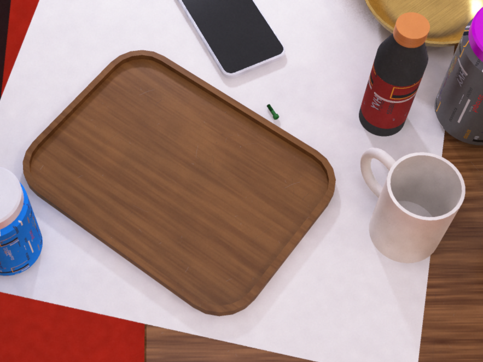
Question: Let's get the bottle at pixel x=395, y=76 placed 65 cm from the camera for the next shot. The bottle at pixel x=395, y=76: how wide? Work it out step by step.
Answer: Depth ≈ 83.6 cm
Edges: (372, 65), (420, 82)
Apparent size = √((420 - 372)² + (82 - 65)²) = 51 px
Focal length ≈ 890 px
Actual size = depth · apparent size / focal length = 83.6 · 51 / 890 = 4.8 cm
